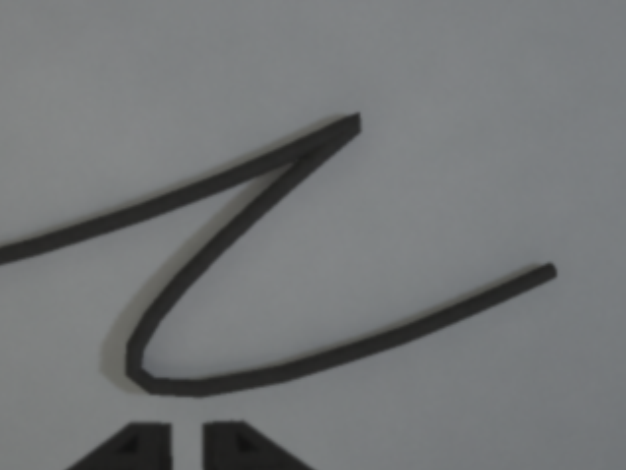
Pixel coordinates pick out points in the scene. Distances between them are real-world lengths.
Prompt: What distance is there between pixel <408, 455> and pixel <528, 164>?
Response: 0.084 m

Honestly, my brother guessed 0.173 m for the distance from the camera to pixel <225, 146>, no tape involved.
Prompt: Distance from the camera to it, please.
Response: 0.179 m

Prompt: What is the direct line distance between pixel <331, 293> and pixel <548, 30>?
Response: 0.098 m

